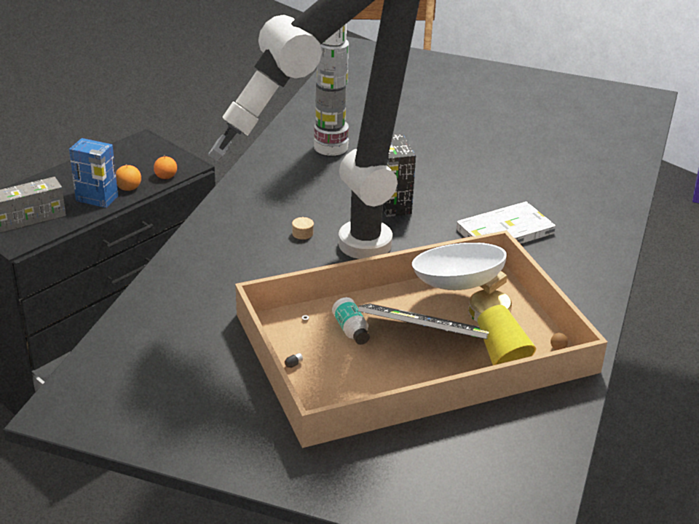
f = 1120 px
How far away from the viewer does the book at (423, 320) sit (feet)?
Around 6.7 feet
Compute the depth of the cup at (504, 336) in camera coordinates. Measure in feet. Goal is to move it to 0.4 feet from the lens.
Around 6.8 feet
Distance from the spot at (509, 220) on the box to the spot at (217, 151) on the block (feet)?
Around 2.4 feet
